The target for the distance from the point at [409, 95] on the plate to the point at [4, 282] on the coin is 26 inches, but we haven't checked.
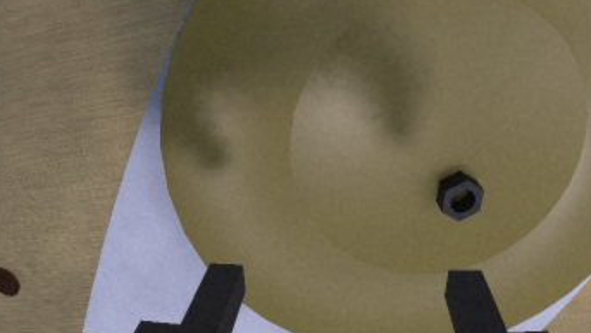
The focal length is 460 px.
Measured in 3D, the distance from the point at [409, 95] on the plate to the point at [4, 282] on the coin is 10 inches.
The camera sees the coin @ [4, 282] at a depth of 9 inches.
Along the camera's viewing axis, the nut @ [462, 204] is 8 inches out.
